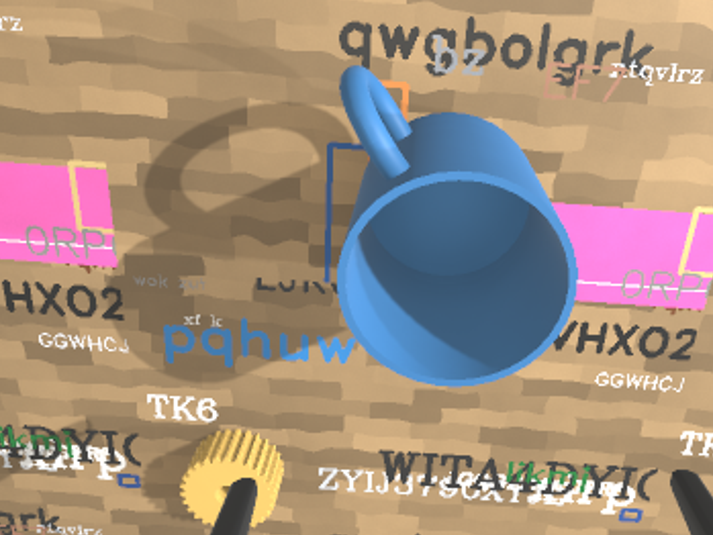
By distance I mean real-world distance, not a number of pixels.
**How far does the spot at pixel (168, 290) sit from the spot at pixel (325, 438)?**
118 mm

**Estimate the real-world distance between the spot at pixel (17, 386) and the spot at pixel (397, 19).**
282 mm

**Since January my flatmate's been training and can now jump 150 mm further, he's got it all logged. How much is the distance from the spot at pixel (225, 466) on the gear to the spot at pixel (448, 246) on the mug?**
167 mm

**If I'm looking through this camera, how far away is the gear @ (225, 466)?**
352 mm

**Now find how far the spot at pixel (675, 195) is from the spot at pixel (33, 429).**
364 mm

